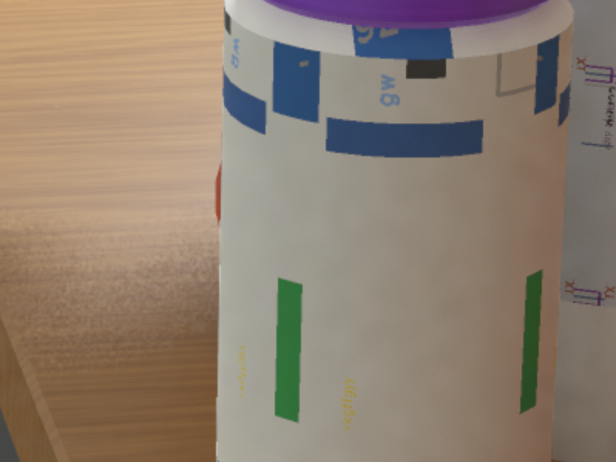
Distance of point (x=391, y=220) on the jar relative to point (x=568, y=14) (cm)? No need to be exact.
6

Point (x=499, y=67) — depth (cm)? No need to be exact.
74

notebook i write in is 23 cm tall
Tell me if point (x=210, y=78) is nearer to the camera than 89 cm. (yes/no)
no

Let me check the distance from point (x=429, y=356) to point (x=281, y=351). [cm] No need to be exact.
3

